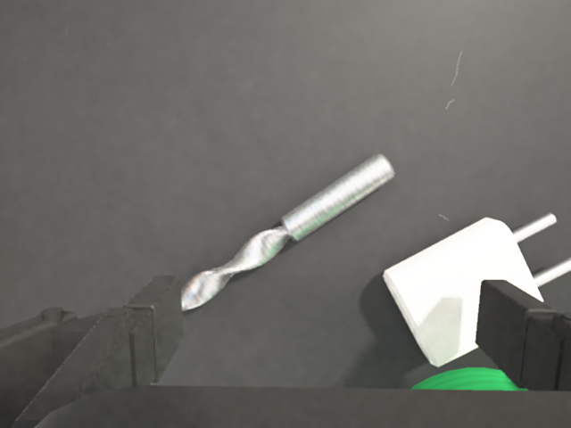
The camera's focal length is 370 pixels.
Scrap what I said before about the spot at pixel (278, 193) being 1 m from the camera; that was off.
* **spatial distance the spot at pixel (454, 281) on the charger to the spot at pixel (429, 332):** 0.02 m
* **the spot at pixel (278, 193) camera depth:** 0.139 m
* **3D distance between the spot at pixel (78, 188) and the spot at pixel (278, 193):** 0.073 m
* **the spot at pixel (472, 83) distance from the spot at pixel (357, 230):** 0.066 m
